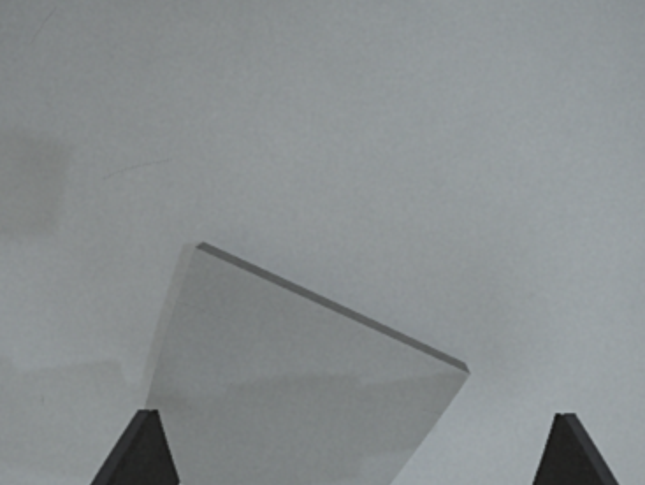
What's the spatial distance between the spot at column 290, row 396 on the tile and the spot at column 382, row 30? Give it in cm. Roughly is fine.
9 cm or so.
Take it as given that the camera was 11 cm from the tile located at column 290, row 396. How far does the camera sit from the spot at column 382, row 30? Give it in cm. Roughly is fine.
9 cm from the camera.
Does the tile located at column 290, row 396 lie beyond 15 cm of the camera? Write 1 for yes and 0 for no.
0
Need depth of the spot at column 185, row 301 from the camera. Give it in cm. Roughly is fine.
The depth is 11 cm.
